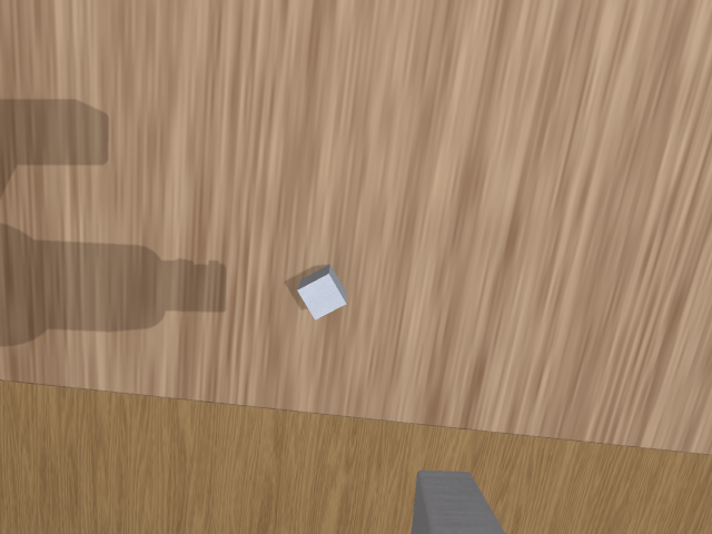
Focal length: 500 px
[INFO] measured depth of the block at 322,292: 9.7 inches.
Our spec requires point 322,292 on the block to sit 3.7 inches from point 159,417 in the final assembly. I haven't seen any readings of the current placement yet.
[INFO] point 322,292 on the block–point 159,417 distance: 41.5 inches.
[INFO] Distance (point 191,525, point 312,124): 50 inches.
